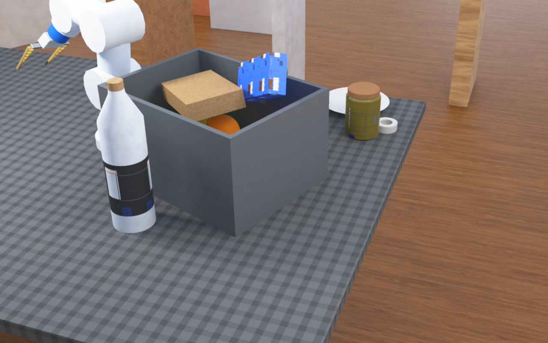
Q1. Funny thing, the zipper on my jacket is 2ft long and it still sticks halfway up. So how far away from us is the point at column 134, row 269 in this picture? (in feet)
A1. 4.2

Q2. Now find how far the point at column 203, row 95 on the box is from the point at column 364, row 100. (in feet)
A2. 1.4

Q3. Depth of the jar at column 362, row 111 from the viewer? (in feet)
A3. 5.5

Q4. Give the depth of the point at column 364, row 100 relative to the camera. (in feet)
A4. 5.5

